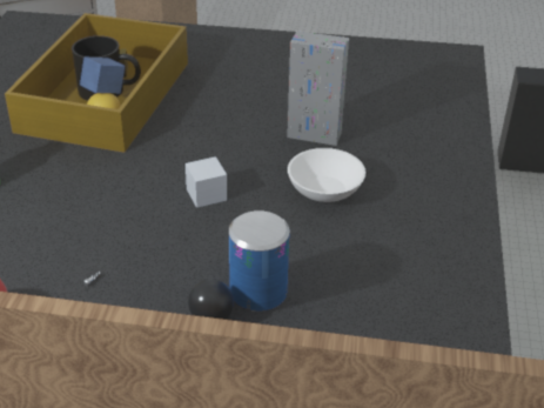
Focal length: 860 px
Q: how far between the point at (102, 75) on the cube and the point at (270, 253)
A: 50.7cm
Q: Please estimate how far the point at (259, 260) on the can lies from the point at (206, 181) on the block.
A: 23.8cm
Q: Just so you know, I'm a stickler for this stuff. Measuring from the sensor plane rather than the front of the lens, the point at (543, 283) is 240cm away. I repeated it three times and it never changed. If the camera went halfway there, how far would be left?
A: 120cm
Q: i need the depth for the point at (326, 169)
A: 131.5cm
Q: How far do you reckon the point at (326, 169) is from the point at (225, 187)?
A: 16.5cm
